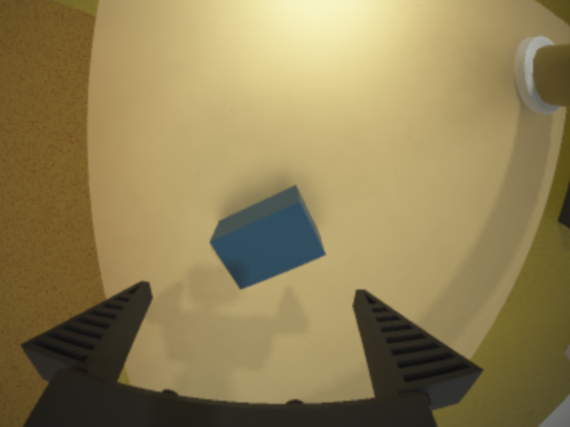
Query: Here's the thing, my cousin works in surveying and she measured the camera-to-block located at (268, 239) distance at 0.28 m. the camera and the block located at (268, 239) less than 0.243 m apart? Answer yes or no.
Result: No
